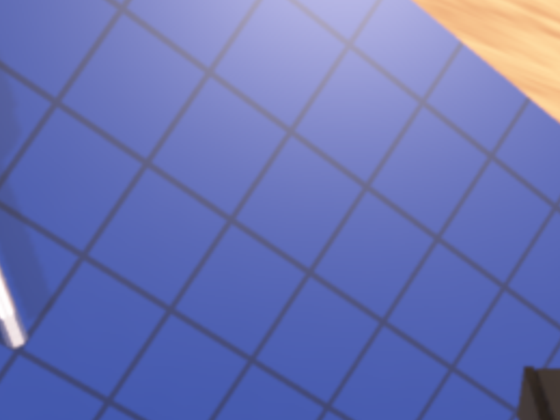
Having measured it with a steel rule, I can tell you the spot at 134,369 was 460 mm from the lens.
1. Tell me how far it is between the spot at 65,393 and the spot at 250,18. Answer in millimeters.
162
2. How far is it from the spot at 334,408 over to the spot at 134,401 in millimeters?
88
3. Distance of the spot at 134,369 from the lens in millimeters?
460
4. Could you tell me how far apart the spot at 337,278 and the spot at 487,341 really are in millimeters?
83
